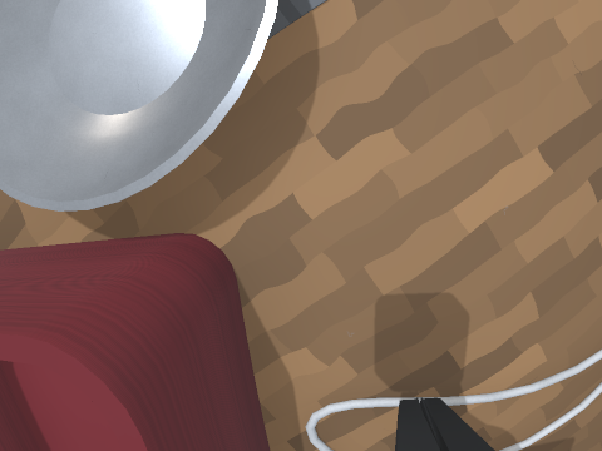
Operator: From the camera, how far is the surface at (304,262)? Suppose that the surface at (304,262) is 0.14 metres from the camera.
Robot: 0.14 metres
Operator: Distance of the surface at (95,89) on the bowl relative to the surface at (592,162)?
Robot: approximately 0.194 metres
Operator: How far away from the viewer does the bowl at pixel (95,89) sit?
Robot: approximately 0.127 metres
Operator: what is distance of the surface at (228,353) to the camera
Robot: approximately 0.121 metres
